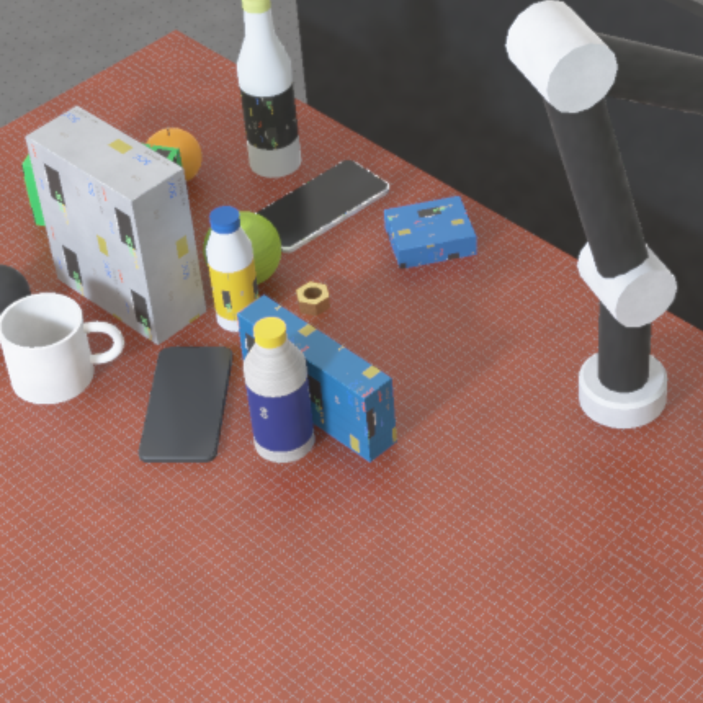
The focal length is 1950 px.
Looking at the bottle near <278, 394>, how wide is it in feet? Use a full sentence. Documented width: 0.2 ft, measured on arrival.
The width of the bottle near <278, 394> is 0.2 ft.

